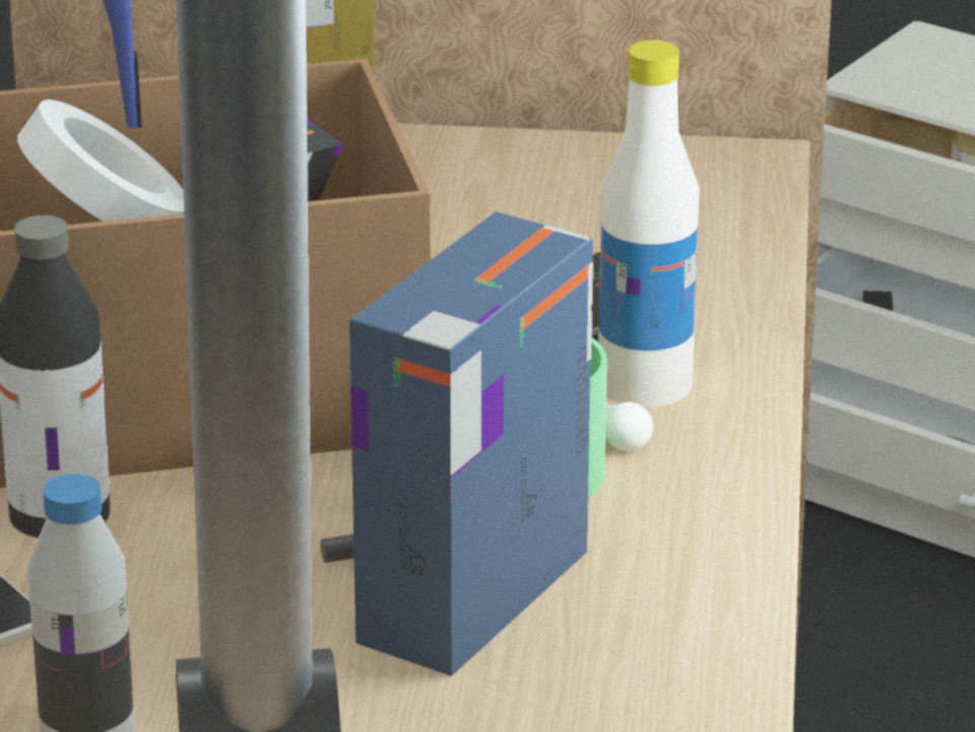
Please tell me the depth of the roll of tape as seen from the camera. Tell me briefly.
Close to 7 feet.
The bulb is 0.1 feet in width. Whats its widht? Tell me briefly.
0.1 feet
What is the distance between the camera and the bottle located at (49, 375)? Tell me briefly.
Depth: 7.3 feet.
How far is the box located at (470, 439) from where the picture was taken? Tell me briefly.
The camera is 6.9 feet from the box located at (470, 439).
